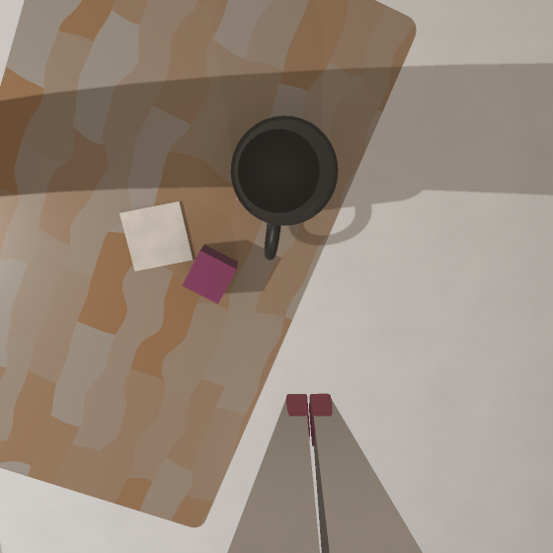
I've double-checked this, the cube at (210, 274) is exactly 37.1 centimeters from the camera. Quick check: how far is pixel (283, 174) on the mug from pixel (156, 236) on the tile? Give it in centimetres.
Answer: 11.5 cm.
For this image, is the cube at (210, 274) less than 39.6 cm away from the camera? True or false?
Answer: True.
